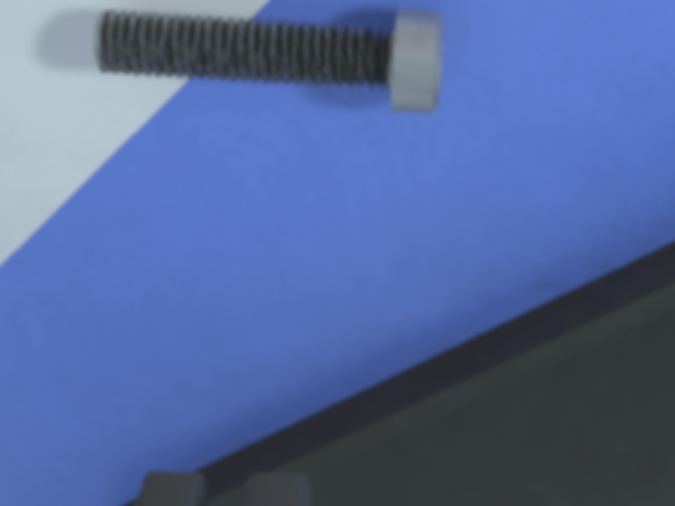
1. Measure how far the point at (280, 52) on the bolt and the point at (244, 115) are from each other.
Around 35 mm, point to point.
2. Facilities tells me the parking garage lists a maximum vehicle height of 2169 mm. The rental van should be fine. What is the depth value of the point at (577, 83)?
The depth is 292 mm.
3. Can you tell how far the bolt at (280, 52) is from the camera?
277 mm, roughly.
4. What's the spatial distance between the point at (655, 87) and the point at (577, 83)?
Around 19 mm.
